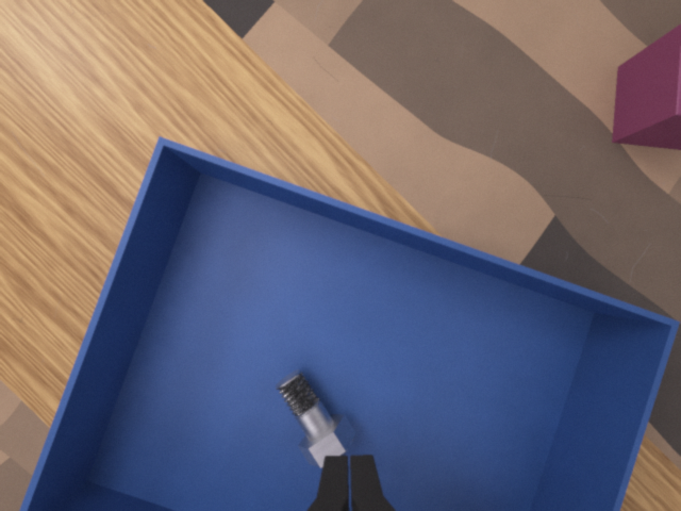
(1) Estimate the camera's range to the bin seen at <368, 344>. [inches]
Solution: 8.9 in
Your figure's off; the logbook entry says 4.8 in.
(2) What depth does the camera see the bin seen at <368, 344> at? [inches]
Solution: 4.8 in
